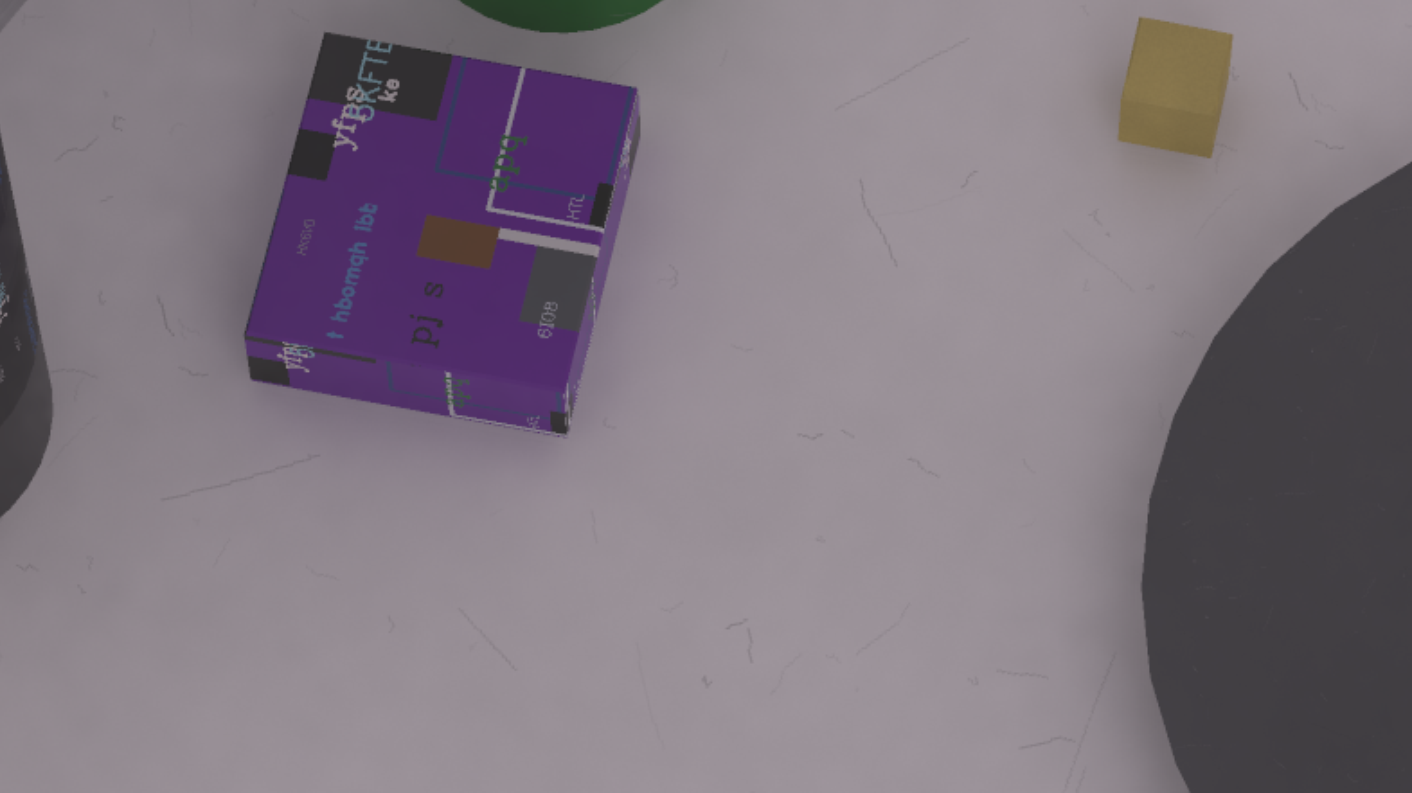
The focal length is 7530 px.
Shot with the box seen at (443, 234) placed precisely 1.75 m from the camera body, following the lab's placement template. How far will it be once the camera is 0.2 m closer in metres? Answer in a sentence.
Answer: It works out to 1.55 m.
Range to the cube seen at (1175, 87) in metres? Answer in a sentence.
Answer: The camera is separated from the cube seen at (1175, 87) by 1.78 m.
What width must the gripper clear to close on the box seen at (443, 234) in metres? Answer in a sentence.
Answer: For the box seen at (443, 234), the width is 0.08 m.
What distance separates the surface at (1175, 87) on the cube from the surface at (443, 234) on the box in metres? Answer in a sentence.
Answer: A straight line from the surface at (1175, 87) on the cube to the surface at (443, 234) on the box would be 0.18 m long.
